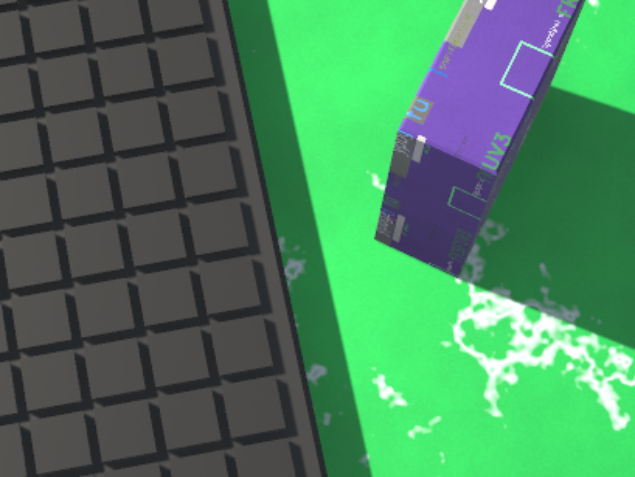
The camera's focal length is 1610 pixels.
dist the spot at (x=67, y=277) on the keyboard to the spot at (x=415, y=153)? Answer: 11.8 cm
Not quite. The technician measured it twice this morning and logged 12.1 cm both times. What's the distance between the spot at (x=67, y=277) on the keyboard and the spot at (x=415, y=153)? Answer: 12.1 cm
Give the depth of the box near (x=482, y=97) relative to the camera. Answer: 44.1 cm
